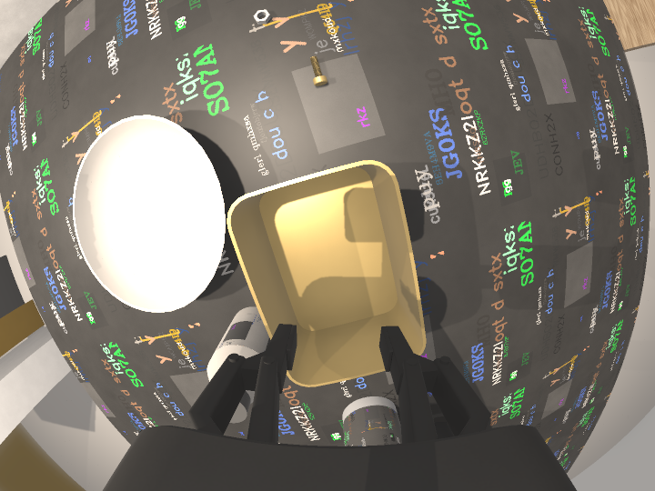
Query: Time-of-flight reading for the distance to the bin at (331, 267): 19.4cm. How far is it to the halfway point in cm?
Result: That would be 9.7cm.
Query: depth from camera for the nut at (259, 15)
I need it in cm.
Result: The z-distance from the camera to the nut at (259, 15) is 14.6cm.
